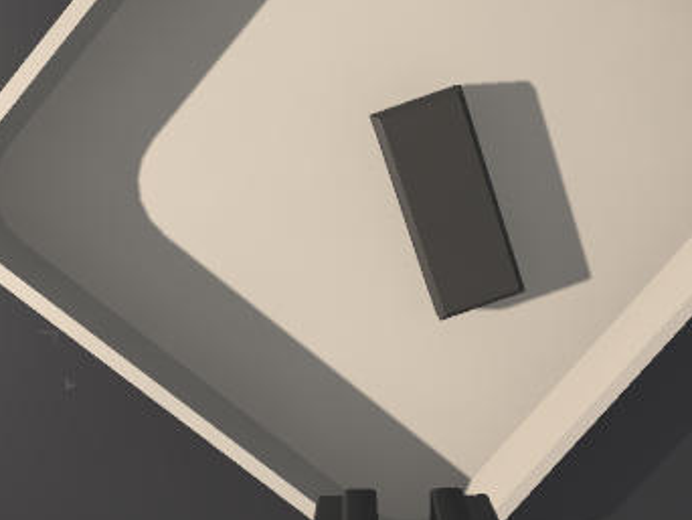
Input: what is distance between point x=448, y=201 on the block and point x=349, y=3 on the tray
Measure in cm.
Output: 5.2
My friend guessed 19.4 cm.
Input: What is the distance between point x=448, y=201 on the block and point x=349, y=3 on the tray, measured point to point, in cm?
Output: 5.2
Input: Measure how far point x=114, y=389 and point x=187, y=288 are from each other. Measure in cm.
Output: 3.3
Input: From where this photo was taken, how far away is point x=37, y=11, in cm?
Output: 19.5
